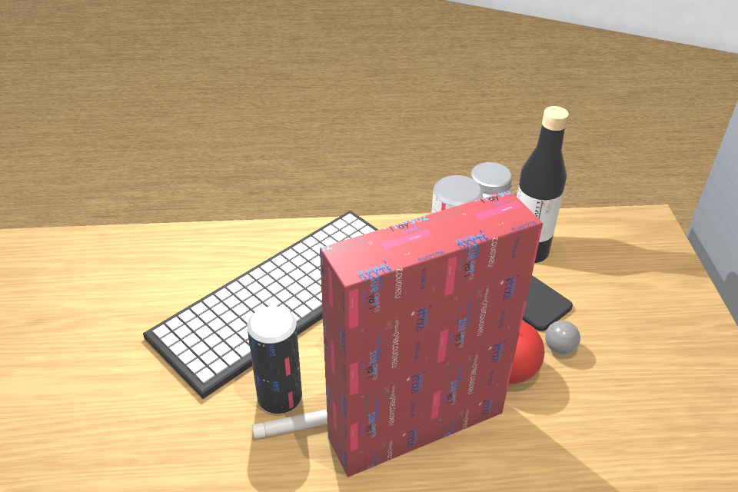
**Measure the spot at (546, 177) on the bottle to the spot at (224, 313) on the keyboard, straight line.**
45.3 centimetres

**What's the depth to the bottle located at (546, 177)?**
98.9 centimetres

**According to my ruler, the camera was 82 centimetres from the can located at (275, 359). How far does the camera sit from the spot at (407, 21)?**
324.6 centimetres

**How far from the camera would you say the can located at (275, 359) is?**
82 centimetres

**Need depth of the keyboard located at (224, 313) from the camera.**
98.9 centimetres

